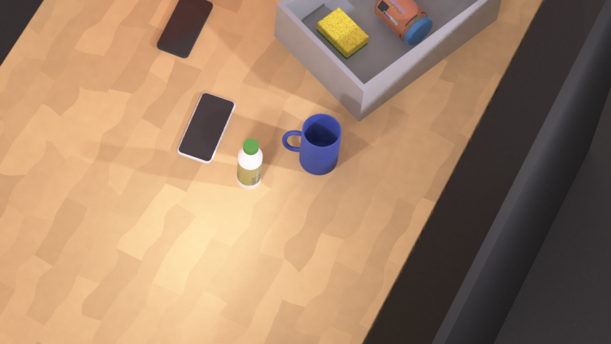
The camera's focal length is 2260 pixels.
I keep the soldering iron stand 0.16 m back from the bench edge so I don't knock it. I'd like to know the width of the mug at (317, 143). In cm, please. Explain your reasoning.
Depth: about 439.6 cm
Edges: (299, 159), (339, 125)
Size in the image = sqrt((339 - 299)^2 + (159 - 125)^2) = 52 px
True size = depth * size in the image / focal length = 439.6 * 52 / 2260 = 10.1 cm
